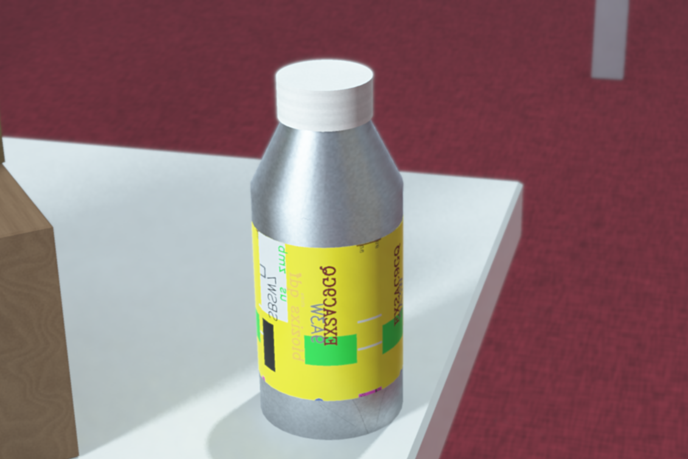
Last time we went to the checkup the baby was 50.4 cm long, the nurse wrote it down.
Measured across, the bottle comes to 4.8 cm.
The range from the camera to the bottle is 44.6 cm.
